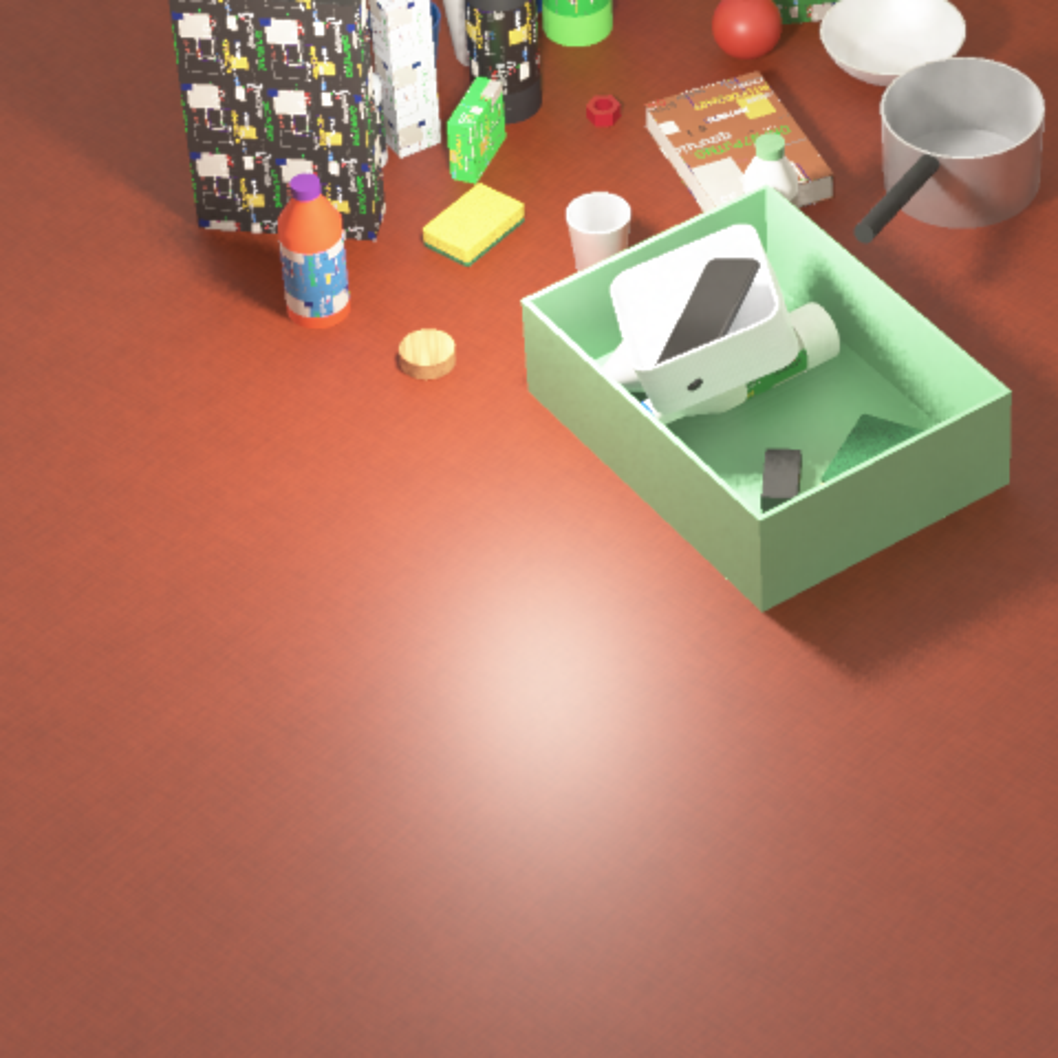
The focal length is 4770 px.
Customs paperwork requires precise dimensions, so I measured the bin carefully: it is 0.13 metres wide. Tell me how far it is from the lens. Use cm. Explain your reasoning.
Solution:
Actual size: about 13.0 cm (given)
Opposite edges: (630, 350), (778, 288)
Size in the image = sqrt((778 - 630)^2 + (350 - 288)^2) = 160 px
Depth = focal length * actual size / size in the image = 4770 * 13.0 / 160 = 387.6 cm
